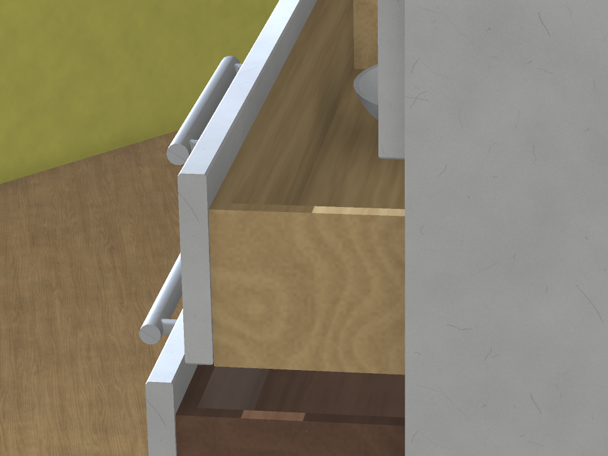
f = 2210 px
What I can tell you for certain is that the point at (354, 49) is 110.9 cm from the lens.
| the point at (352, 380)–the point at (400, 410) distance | 3.6 cm. |
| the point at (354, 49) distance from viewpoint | 110.9 cm. |
